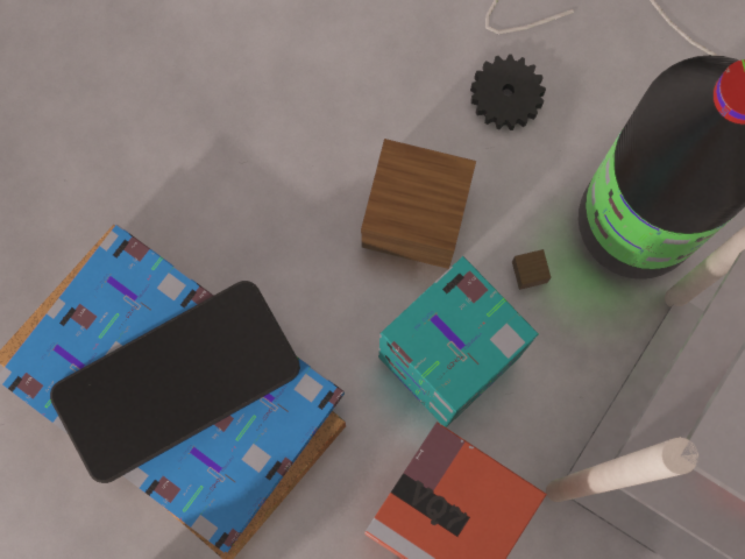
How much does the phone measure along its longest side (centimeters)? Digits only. 15.4
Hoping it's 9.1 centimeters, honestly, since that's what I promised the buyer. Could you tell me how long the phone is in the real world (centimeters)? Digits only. 15.4
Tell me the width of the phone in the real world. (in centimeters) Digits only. 7.5
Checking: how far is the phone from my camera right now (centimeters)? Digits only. 96.8
